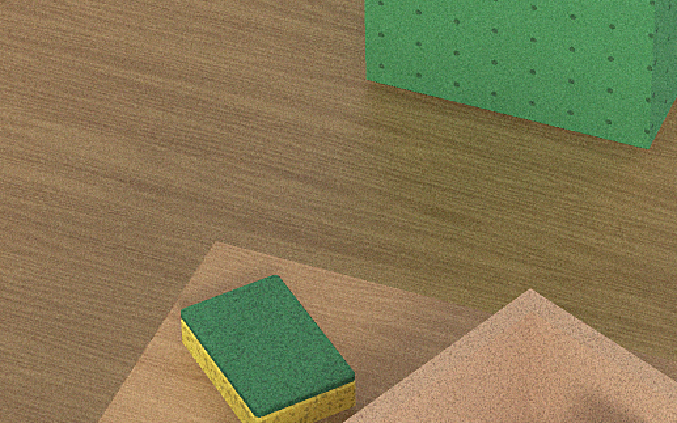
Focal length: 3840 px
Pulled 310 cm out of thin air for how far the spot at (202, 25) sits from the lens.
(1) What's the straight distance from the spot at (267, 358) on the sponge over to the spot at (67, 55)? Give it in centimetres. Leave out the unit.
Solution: 145
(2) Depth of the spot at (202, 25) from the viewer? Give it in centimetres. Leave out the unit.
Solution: 381
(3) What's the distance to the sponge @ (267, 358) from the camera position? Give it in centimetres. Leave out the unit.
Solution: 237
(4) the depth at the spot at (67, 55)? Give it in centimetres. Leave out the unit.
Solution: 378
